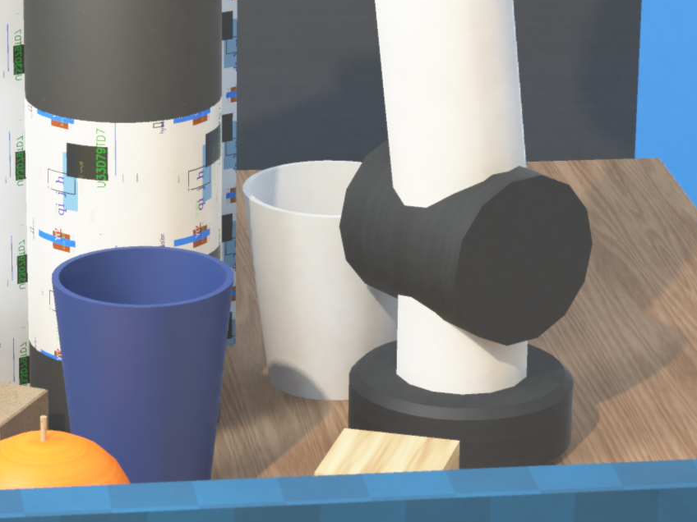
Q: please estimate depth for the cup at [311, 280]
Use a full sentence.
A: The cup at [311, 280] has a depth from the camera of 1.57 m.
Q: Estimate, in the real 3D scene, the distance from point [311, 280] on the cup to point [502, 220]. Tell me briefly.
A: Point [311, 280] on the cup and point [502, 220] are 0.13 m apart.
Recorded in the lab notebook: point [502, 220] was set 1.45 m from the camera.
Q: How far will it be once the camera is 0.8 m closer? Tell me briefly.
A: That would be 0.65 m.
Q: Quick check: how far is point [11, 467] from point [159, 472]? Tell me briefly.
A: The 3D distance between point [11, 467] and point [159, 472] comes to 0.09 m.
